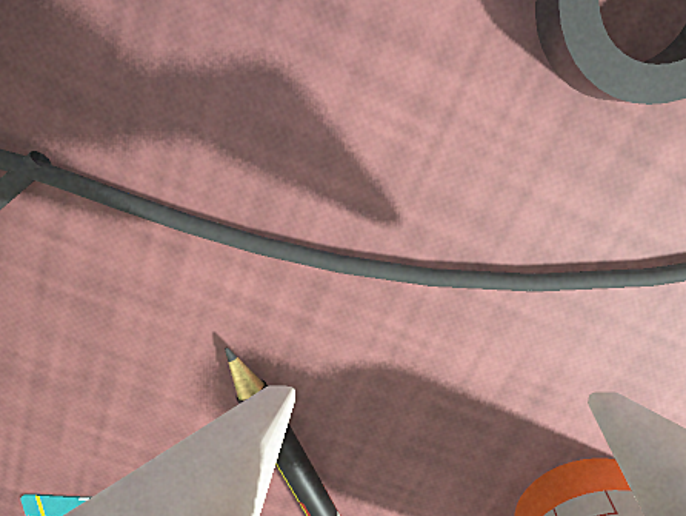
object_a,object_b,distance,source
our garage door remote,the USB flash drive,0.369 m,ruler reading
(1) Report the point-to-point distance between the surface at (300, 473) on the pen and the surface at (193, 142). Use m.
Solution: 0.117 m.
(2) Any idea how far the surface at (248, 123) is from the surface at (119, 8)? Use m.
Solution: 0.041 m.
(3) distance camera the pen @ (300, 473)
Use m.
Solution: 0.167 m.
